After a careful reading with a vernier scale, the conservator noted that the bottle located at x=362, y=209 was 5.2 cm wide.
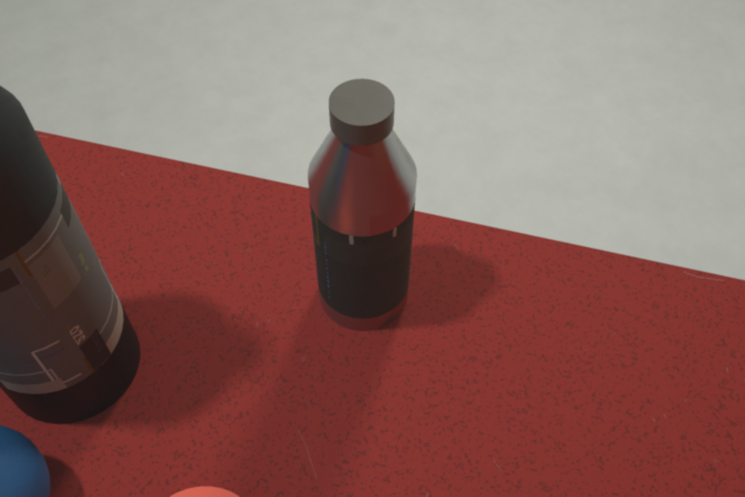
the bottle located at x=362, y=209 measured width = 5.2 cm.
